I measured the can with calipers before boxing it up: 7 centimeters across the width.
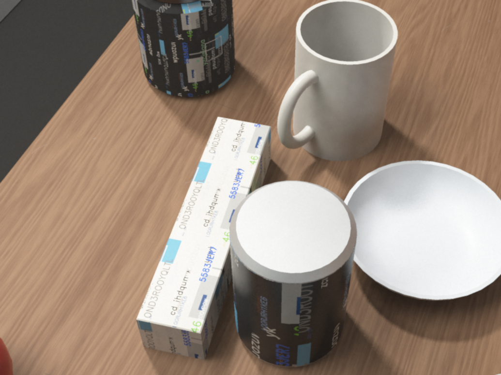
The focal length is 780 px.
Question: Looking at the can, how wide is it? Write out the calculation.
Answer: Real size ~ 7.0 cm (your figure)
So the width is 7.0 cm.
